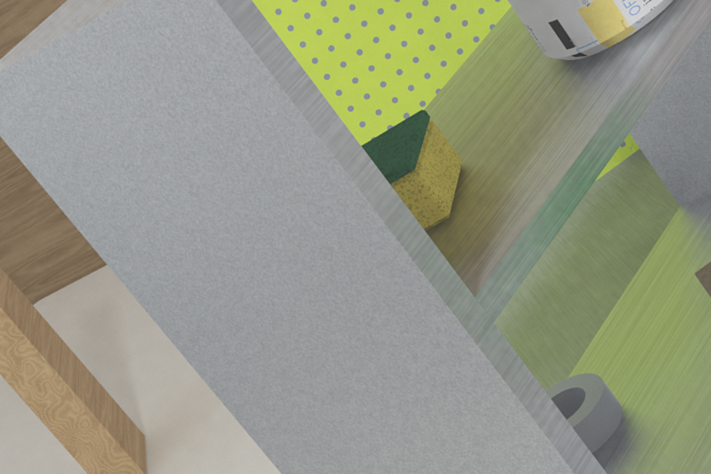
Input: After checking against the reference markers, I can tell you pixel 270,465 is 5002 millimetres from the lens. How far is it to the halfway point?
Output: 2501 millimetres
